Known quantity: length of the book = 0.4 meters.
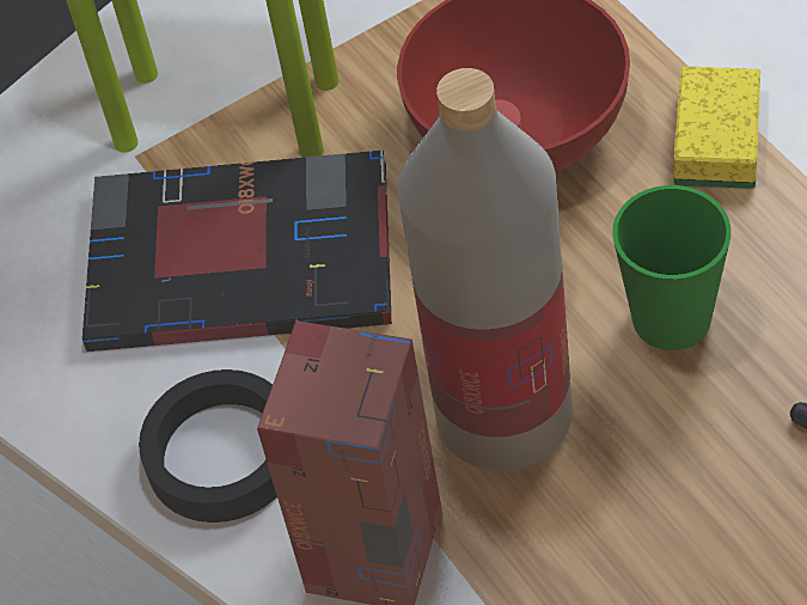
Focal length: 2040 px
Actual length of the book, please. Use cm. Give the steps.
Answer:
Physical size = 40.0 cm (your figure)
Answer: 40.0 cm
